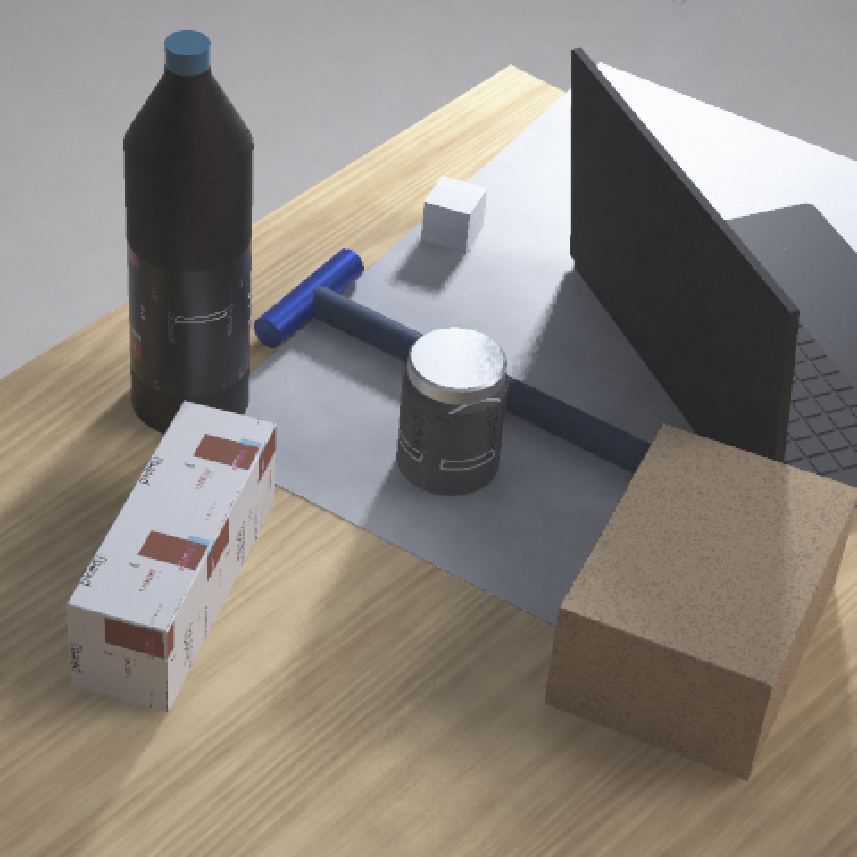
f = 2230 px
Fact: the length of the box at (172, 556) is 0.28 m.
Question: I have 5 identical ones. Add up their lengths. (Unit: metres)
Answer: 1.4 m

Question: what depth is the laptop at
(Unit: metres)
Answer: approx. 1.96 m

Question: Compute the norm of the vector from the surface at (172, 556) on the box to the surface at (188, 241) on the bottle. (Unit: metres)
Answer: approx. 0.28 m

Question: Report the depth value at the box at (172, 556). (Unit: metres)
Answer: approx. 1.84 m

